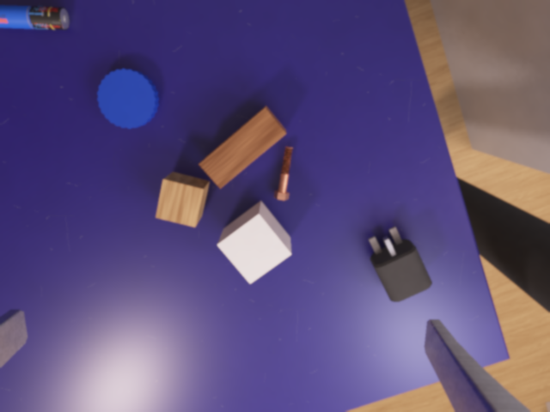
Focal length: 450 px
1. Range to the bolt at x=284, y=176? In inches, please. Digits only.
17
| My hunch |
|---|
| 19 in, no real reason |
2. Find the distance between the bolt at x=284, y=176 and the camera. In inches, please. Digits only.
17
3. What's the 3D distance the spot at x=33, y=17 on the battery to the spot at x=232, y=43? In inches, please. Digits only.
7
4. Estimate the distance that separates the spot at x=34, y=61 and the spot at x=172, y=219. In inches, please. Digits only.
8
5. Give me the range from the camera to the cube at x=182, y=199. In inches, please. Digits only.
16
